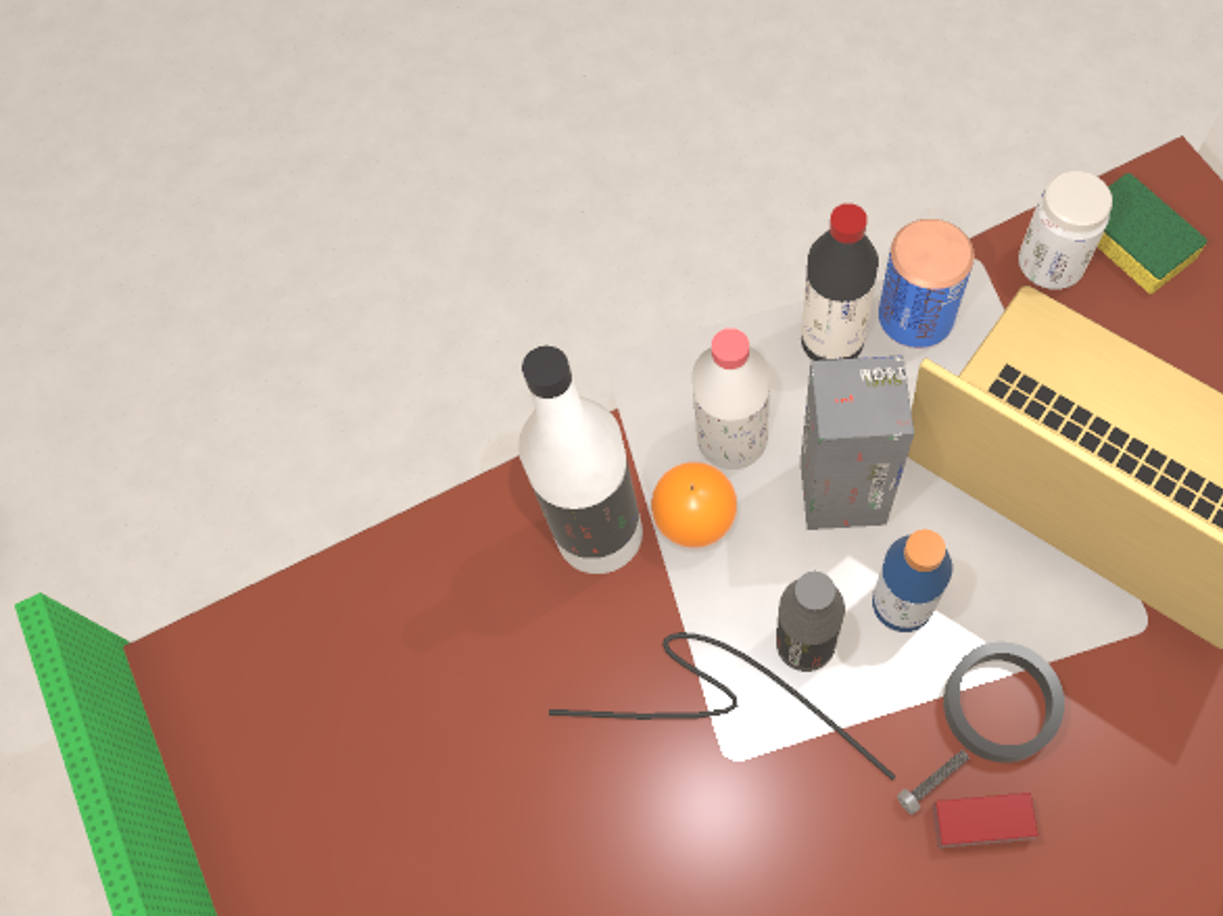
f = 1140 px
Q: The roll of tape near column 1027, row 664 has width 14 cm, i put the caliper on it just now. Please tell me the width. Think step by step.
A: Physical span = 14.0 cm, as given
Answer: 14.0 cm
